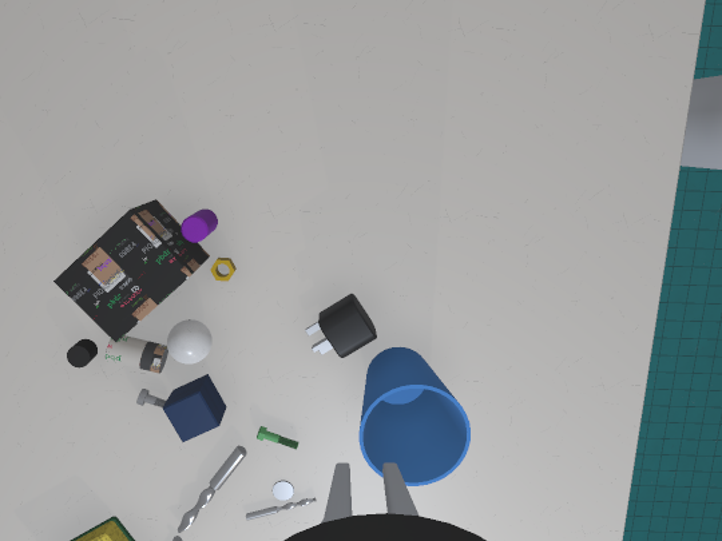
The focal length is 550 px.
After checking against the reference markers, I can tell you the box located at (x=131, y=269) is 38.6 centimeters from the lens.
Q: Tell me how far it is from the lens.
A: 38.6 centimeters
